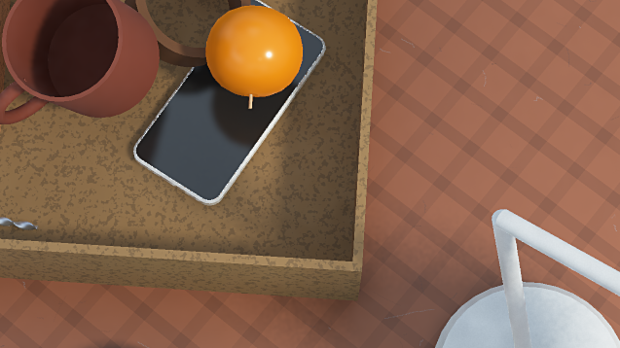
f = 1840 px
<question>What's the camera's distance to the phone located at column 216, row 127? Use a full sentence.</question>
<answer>The phone located at column 216, row 127 sits 1.37 metres from the camera.</answer>
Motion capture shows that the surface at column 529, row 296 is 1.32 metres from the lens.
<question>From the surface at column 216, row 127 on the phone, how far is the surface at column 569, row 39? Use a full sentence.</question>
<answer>The direct distance between the surface at column 216, row 127 on the phone and the surface at column 569, row 39 works out to 0.28 metres.</answer>
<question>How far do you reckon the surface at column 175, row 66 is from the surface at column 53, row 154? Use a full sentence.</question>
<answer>Going straight from the surface at column 175, row 66 to the surface at column 53, row 154 covers 0.11 metres.</answer>
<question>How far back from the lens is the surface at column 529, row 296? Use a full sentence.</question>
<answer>The depth at the surface at column 529, row 296 is 1.32 metres.</answer>
